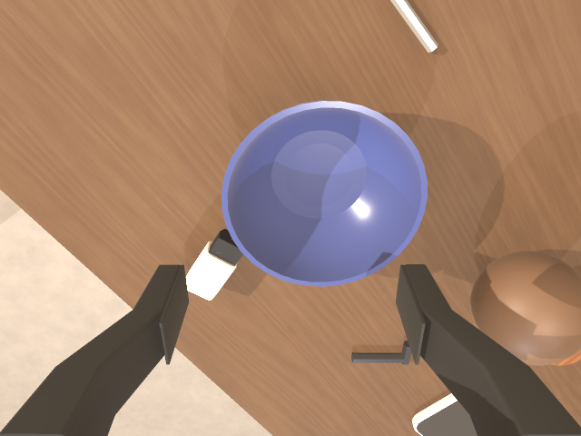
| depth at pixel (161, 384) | 138 cm. |
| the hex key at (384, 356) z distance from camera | 33 cm. |
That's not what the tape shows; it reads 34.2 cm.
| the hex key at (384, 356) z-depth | 34.2 cm. |
